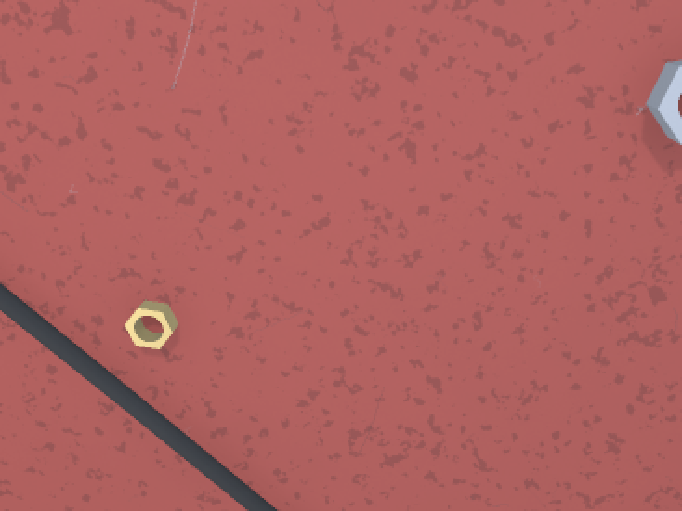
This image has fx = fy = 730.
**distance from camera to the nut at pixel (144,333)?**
7in

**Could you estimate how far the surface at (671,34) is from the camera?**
5.8in

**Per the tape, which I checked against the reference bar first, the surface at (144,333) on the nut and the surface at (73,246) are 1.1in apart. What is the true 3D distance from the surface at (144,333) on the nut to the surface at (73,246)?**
1.1in

